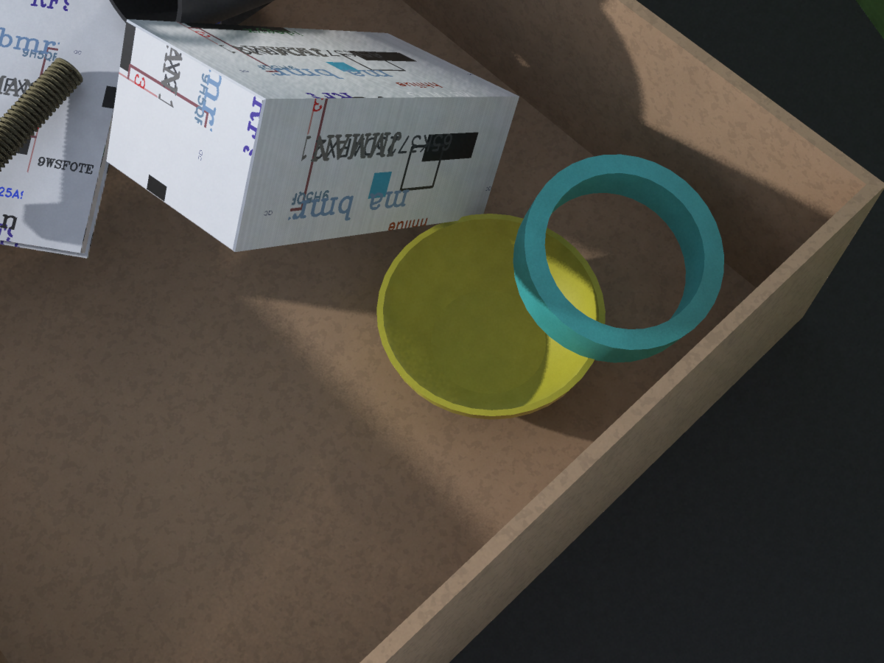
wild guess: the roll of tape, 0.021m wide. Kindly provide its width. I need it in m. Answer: 0.094m
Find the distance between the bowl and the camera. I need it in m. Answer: 0.557m
